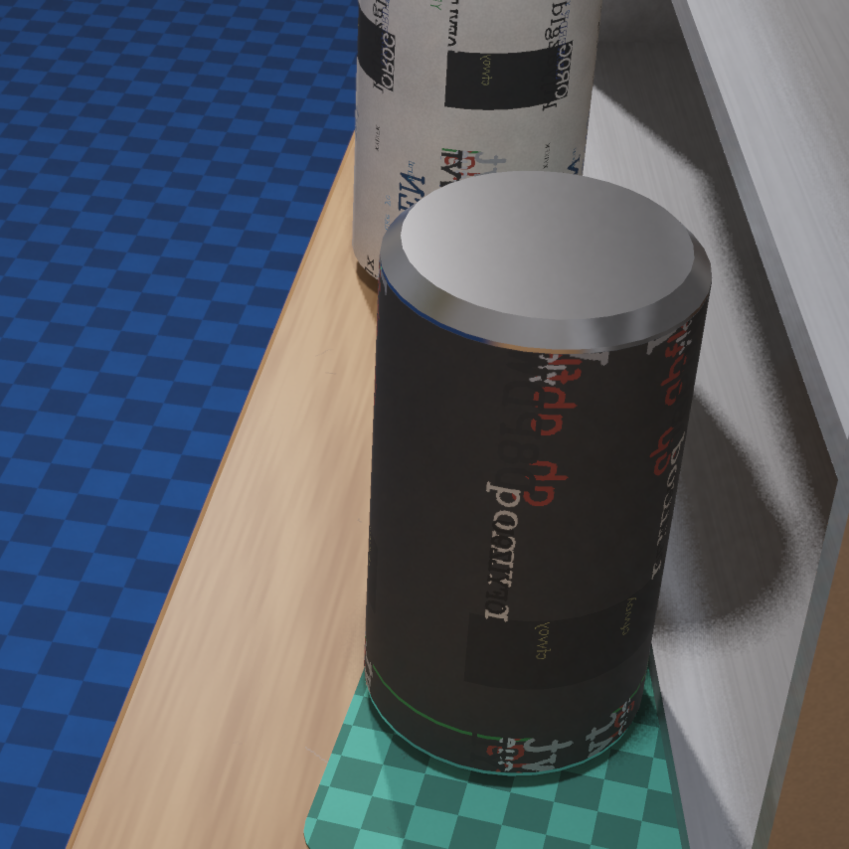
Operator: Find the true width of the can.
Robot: Approx. 64 millimeters.
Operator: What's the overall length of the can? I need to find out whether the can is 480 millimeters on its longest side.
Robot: Approx. 132 millimeters.
